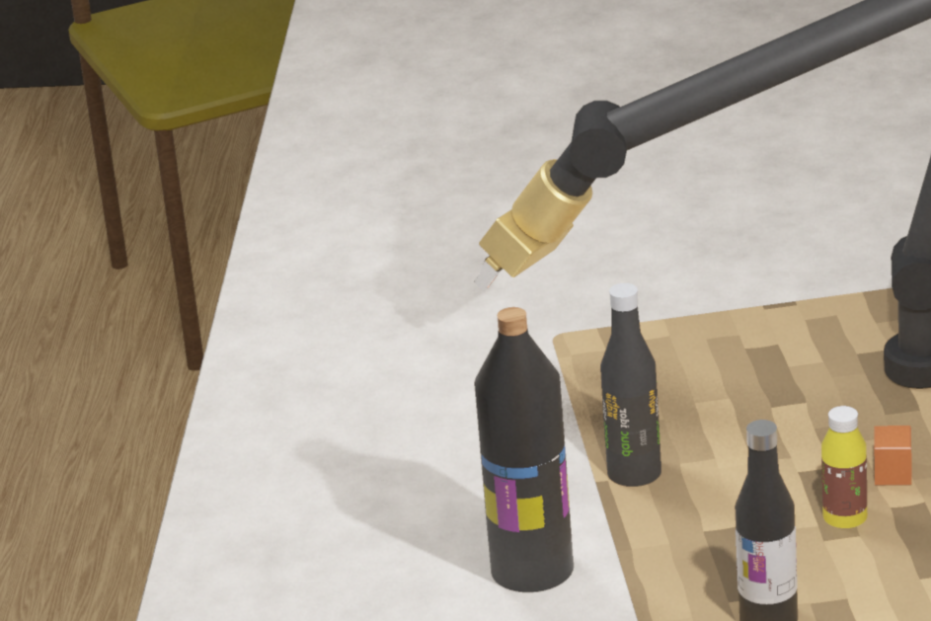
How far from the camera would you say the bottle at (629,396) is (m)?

3.38

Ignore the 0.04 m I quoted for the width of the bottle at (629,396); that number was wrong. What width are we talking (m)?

0.06

